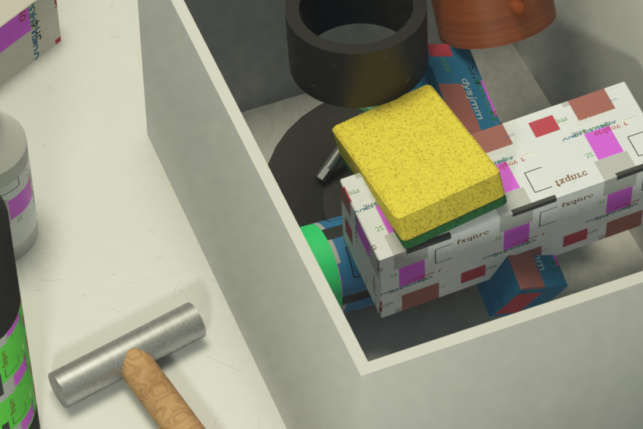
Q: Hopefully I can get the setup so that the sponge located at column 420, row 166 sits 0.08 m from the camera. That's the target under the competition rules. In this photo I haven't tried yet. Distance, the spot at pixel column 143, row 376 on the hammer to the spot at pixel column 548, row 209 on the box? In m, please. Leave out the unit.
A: 0.3
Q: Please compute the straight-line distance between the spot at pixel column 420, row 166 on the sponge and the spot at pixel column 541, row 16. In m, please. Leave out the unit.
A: 0.17
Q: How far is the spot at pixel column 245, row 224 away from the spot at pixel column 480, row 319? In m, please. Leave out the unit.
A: 0.21
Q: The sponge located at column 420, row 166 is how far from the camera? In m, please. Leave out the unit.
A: 1.51
